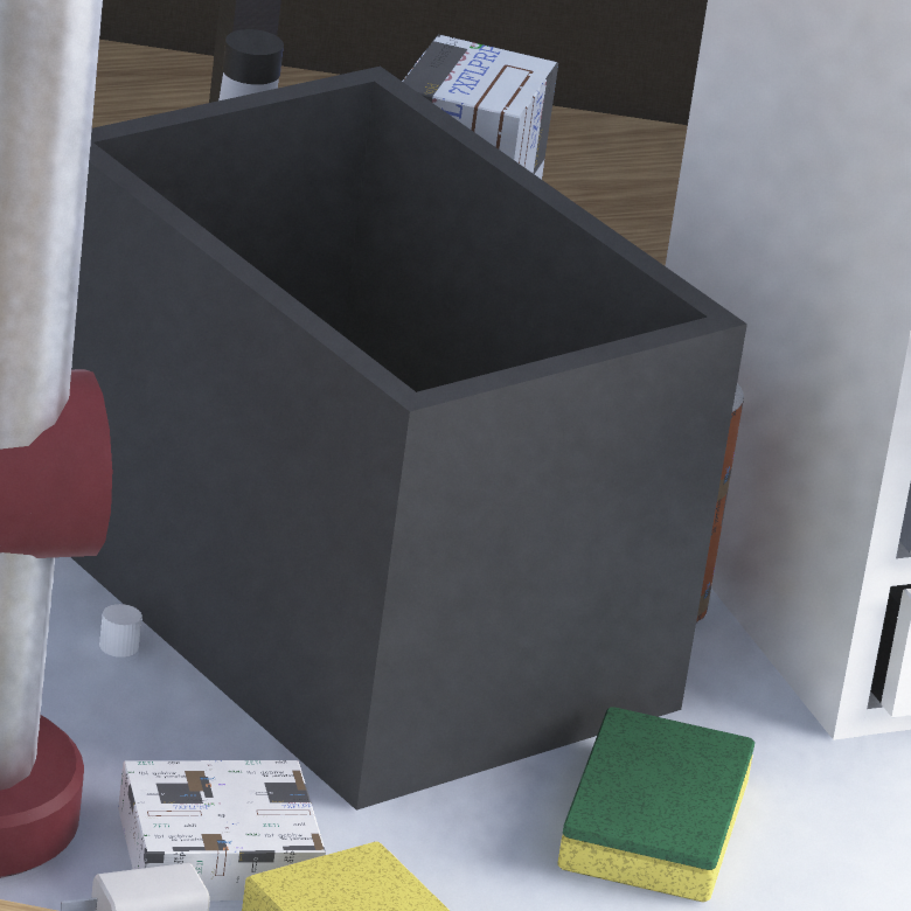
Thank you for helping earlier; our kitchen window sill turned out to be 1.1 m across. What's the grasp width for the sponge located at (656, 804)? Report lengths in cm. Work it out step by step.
Distance from the camera ~ 238.4 cm
Edges: (578, 785), (734, 821)
Size in pixels = sqrt((734 - 578)**2 + (821 - 785)**2) = 160 px
Focal length ~ 5030 px
Physical size = distance from the camera * size in pixels / focal length = 238.4 * 160 / 5030 = 7.6 cm
